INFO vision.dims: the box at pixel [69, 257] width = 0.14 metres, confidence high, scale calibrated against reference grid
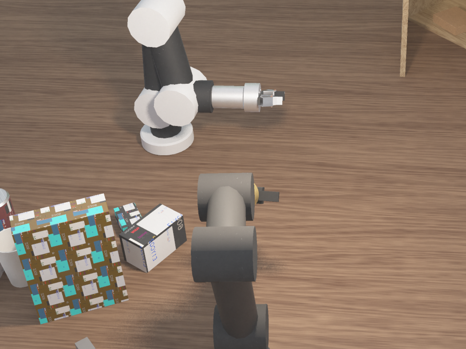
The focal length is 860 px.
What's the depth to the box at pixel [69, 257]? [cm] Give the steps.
True size = 14.0 cm, as given
Edges: (23, 270), (117, 247)
Size in pixels = sqrt((117 - 23)**2 + (270 - 247)**2) = 97 px
Depth = focal length * true size / size in pixels = 860 * 14.0 / 97 = 124.1 cm
